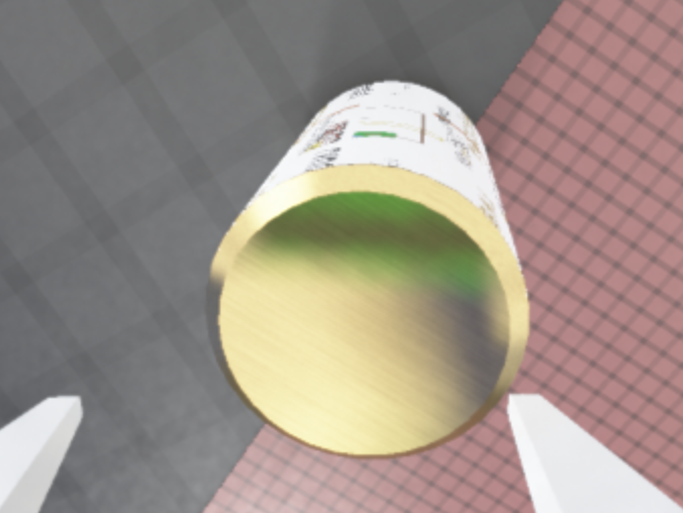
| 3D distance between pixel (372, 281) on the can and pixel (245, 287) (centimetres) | 2.5 |
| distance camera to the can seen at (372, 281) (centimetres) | 14.9 |
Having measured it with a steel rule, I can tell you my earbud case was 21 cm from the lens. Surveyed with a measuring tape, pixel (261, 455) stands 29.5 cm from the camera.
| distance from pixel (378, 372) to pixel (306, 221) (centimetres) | 3.3 |
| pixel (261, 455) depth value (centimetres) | 29.5 |
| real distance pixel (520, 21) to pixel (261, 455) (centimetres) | 18.1 |
